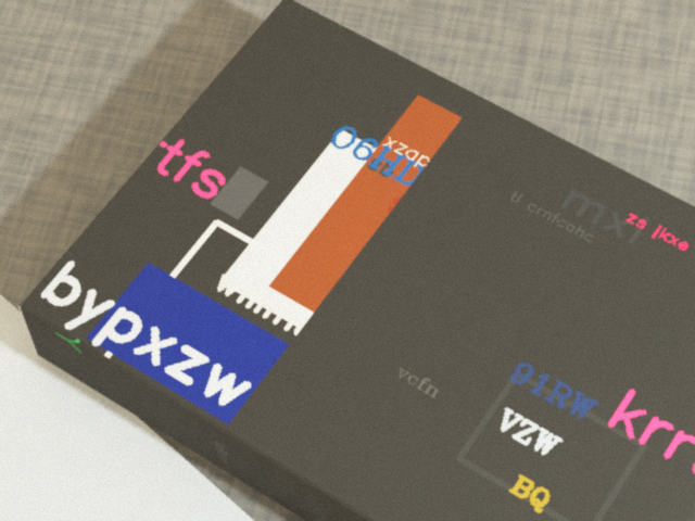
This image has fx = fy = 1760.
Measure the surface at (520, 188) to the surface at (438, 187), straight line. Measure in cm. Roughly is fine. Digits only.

3

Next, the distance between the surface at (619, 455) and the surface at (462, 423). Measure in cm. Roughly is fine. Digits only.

5

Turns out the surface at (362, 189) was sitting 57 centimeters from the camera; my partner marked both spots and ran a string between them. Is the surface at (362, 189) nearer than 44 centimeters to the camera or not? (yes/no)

no

